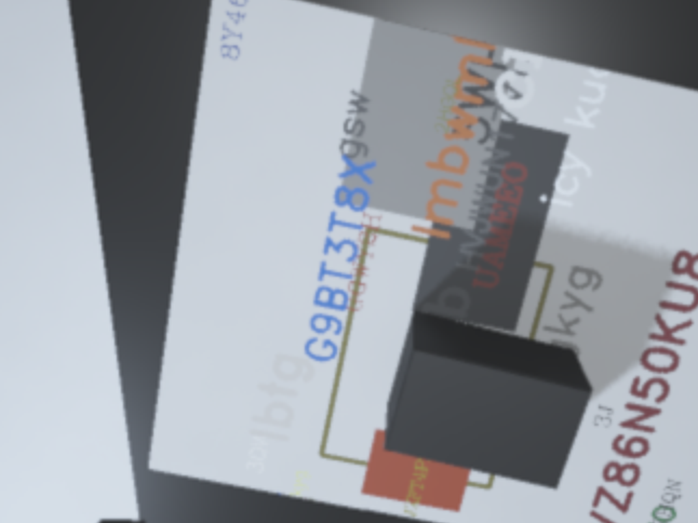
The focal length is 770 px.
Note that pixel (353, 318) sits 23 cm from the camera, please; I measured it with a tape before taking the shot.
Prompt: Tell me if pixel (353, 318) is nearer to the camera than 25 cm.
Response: yes

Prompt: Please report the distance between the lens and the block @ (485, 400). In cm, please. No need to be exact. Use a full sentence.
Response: The range from the camera to the block @ (485, 400) is 20 cm.

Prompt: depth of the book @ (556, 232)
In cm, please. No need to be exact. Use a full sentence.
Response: The book @ (556, 232) is at a depth of 22 cm.

